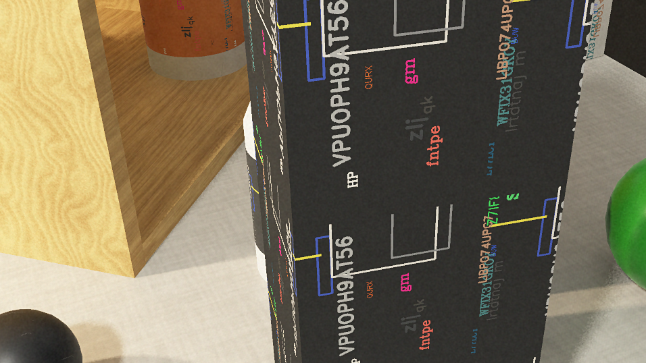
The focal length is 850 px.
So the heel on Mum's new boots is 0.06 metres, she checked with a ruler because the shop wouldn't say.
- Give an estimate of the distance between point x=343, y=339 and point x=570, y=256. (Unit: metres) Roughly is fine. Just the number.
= 0.17
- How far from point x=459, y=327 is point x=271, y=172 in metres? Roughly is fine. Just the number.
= 0.07
